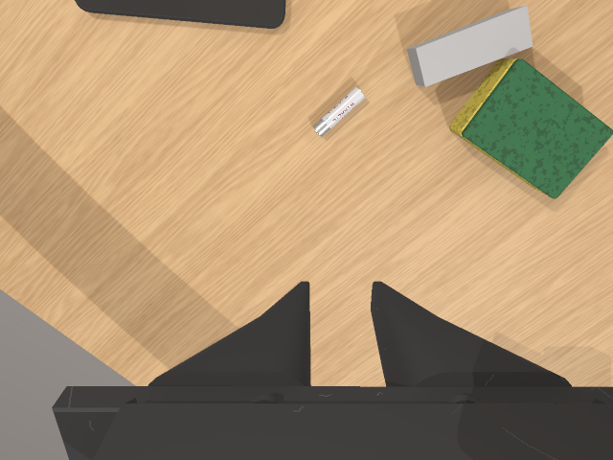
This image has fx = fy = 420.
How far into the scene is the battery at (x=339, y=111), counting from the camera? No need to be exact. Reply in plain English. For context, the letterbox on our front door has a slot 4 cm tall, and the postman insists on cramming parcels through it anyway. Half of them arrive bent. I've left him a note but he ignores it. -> The range from the camera to the battery at (x=339, y=111) is 32 cm.
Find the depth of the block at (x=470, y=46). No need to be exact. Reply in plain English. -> The distance between the lens and the block at (x=470, y=46) is 29 cm.
